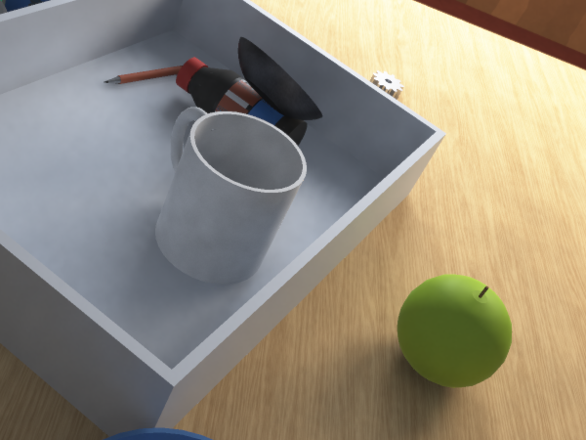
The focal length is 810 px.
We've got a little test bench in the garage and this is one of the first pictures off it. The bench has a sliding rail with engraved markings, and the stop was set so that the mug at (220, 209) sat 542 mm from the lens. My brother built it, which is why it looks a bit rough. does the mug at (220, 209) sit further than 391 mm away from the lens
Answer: yep
